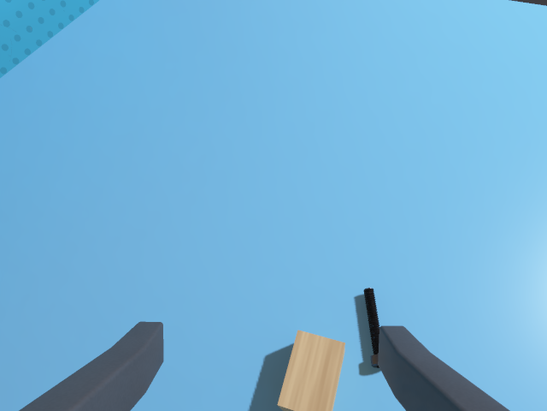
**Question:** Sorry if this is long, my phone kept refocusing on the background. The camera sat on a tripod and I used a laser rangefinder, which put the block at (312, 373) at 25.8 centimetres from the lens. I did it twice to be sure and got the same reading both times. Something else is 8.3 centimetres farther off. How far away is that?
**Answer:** 34.1 centimetres

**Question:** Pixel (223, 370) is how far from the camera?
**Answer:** 29.2 centimetres

